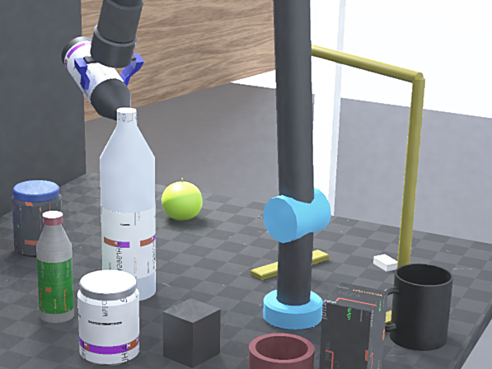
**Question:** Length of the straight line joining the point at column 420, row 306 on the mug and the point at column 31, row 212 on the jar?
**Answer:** 0.72 m

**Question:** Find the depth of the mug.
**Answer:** 1.71 m

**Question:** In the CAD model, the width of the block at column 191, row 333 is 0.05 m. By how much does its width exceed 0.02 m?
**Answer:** 0.03 m

